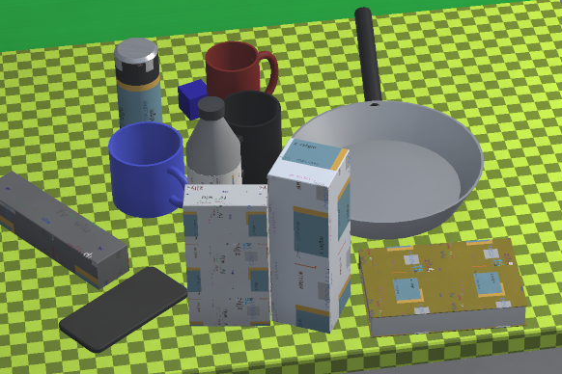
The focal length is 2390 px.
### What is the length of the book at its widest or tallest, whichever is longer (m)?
~0.18 m

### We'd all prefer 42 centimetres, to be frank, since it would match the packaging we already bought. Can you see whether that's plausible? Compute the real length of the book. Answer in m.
~0.18 m

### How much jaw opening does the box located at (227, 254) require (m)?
~0.09 m

